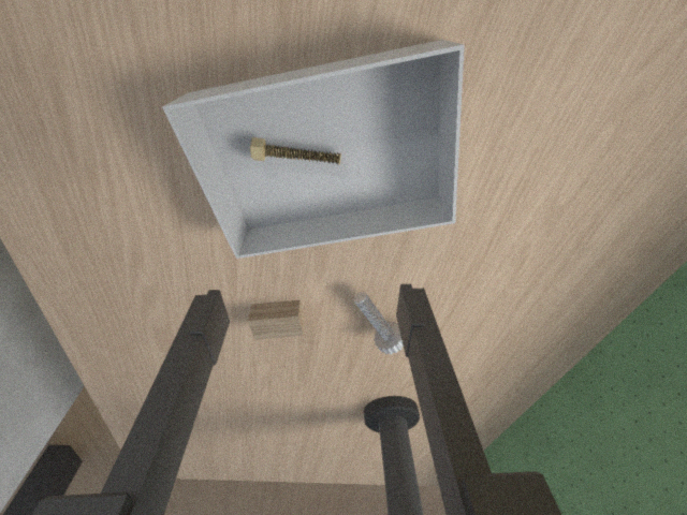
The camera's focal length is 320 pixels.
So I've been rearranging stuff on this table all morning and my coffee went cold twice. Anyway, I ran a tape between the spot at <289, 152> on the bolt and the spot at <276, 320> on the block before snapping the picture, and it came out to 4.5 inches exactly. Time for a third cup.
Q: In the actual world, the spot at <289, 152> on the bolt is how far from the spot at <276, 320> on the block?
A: 4.5 inches
